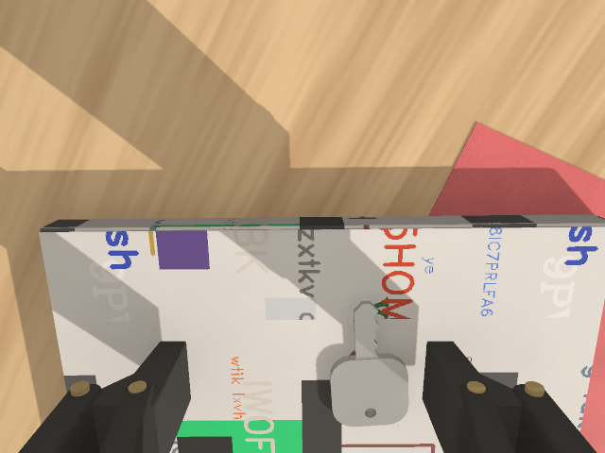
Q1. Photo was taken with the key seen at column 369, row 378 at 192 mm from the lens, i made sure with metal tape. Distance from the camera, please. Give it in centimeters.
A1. 19.2 centimeters

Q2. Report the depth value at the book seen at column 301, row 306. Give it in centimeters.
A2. Roughly 18.8 centimeters

